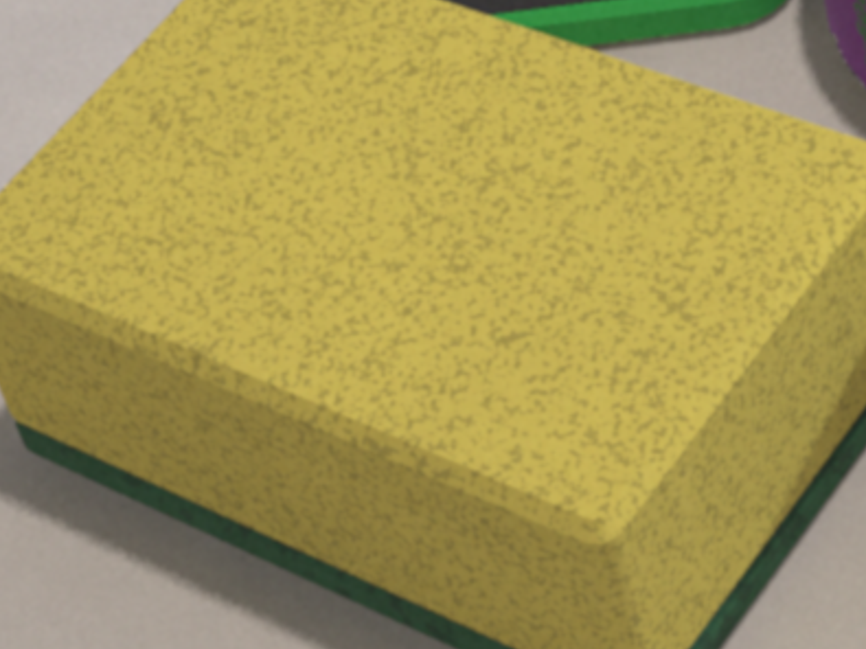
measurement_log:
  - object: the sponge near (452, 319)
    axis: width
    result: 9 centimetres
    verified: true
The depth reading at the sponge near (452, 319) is 45 centimetres.
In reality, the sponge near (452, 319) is 9 centimetres wide.
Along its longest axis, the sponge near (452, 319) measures 13 centimetres.
